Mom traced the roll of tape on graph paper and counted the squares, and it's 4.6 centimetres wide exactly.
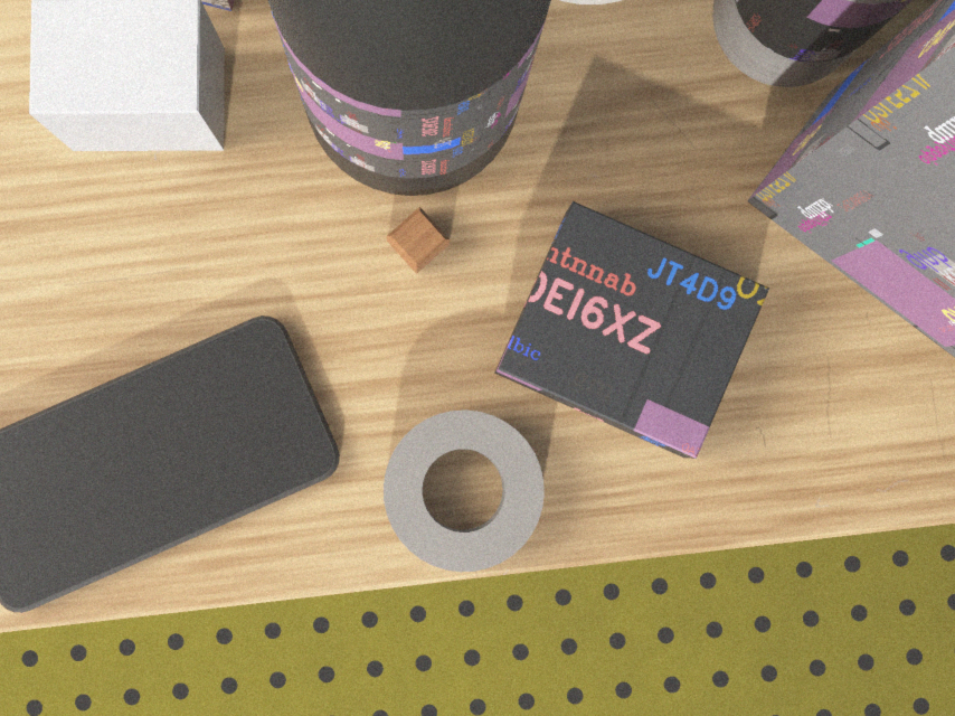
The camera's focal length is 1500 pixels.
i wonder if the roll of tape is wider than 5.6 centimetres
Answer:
nope
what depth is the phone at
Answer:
44.3 centimetres
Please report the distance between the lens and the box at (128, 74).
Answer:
40.6 centimetres
